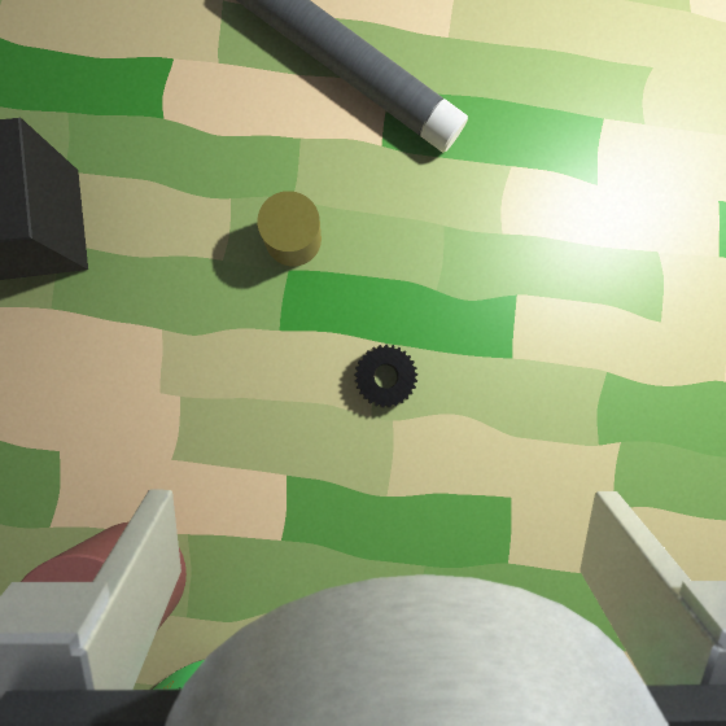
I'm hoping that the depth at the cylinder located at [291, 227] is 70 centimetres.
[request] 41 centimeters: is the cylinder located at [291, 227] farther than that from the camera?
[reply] No
